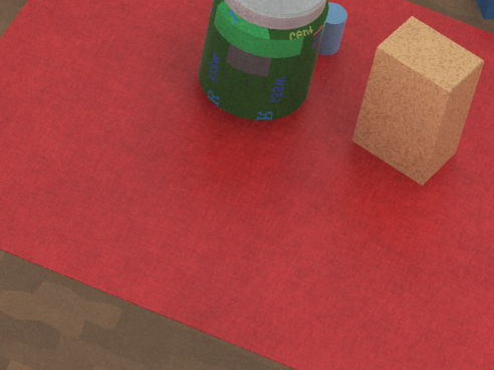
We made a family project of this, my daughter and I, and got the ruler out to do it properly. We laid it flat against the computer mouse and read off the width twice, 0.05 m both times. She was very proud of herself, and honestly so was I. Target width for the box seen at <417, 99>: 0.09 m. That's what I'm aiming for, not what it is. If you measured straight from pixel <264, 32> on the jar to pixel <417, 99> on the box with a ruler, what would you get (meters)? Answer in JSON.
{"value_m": 0.11}
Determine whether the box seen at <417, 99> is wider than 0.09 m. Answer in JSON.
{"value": false}
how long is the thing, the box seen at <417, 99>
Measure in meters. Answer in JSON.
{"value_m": 0.11}
